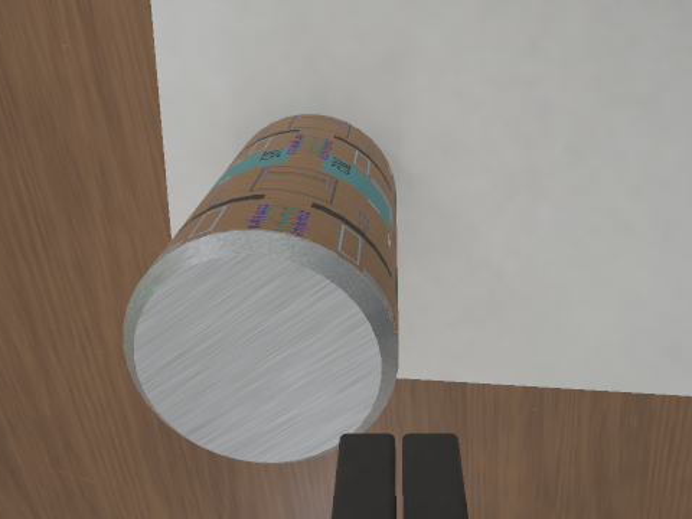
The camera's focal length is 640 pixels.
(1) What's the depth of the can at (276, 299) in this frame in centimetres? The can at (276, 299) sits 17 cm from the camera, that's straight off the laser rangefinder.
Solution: 17 cm
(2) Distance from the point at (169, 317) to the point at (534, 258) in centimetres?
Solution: 20.2 cm
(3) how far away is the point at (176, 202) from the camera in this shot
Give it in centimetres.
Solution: 31.8 cm
